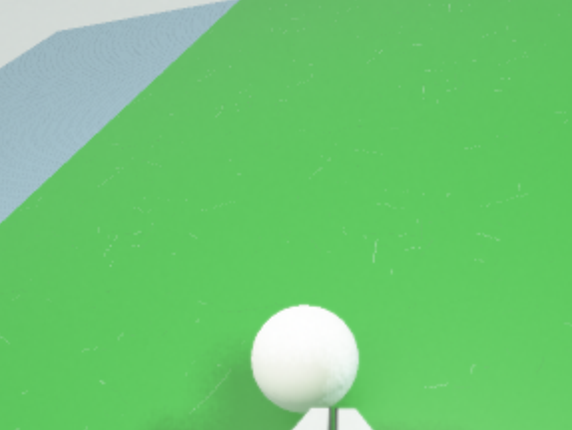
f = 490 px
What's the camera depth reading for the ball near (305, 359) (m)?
About 0.156 m
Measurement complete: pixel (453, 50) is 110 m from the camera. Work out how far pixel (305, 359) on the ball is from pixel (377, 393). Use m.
About 0.041 m
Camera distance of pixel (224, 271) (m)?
About 0.264 m
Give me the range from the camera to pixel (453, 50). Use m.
That 110 m doesn't fit this picture. I'd estimate 0.413 m.
